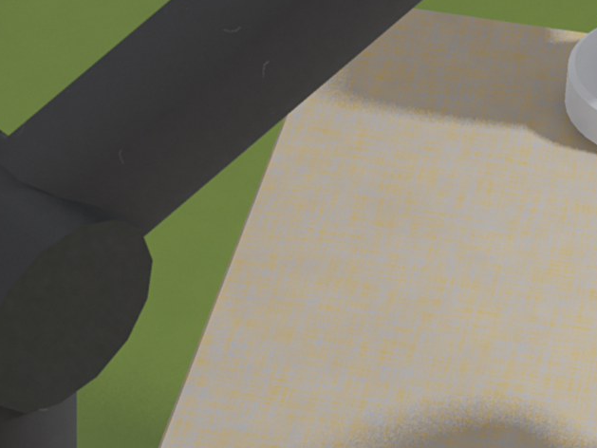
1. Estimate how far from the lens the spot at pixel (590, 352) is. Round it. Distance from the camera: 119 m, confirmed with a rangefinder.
It looks closer to 119 centimeters, so I'd double-check that 119 m.
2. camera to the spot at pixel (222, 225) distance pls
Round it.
approximately 228 centimeters
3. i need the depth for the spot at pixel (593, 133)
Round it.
approximately 131 centimeters
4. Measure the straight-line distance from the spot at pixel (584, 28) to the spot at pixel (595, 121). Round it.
approximately 123 centimeters
